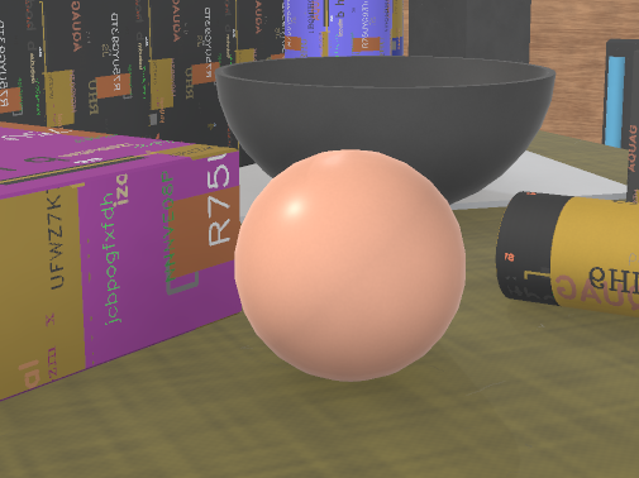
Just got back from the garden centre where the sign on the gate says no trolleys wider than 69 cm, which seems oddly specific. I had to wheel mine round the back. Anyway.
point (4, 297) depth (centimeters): 29.4
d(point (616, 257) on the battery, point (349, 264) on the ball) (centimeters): 10.2
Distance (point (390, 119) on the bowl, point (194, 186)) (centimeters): 12.4
